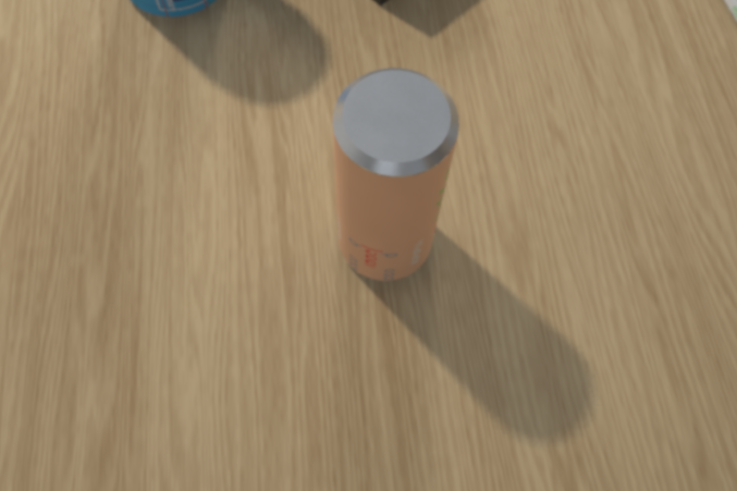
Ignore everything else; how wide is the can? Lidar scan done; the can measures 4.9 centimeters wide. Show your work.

True size = 4.9 cm (your figure)
There's nothing to calculate: the width is 4.9 cm.
